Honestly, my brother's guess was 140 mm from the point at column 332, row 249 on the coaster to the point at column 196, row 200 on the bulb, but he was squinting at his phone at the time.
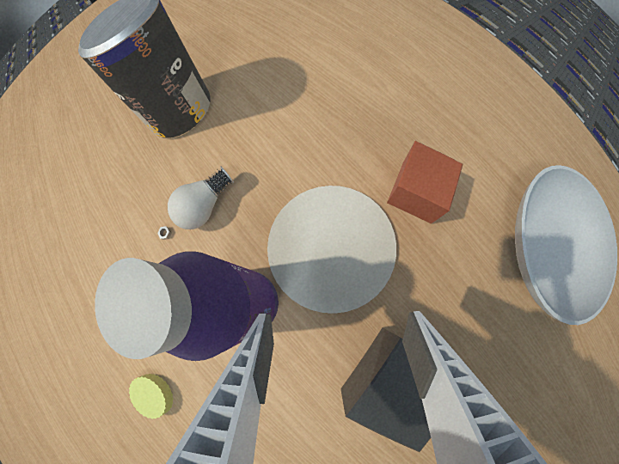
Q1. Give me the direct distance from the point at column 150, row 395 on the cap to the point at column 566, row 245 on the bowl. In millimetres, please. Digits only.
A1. 376

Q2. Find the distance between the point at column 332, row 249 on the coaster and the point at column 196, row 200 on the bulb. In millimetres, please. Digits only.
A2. 101

